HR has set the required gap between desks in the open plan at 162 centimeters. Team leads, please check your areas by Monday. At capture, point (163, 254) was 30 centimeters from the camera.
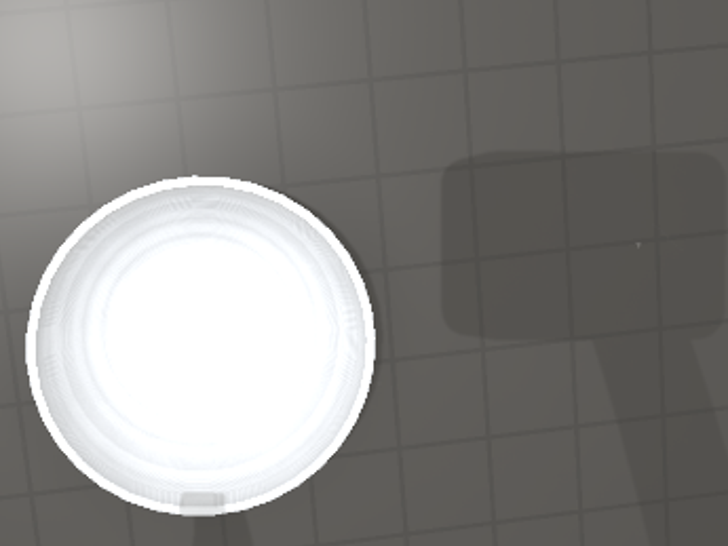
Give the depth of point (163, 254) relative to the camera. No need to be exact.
30 centimeters.
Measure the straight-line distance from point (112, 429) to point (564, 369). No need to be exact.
Approximately 14 centimeters.
